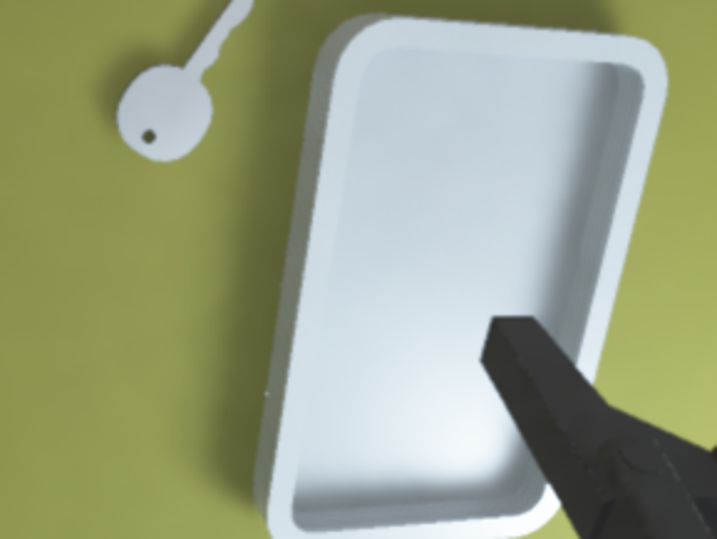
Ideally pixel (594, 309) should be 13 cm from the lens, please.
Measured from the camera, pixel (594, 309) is 28.9 cm away.
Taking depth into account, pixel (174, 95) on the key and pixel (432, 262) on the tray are 10 cm apart.
